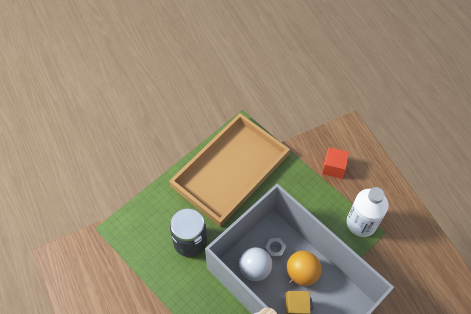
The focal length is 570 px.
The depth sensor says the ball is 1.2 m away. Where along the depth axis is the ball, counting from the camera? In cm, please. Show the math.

Distance ≈ 120.0 cm (as stated)
Answer: 120.0 cm
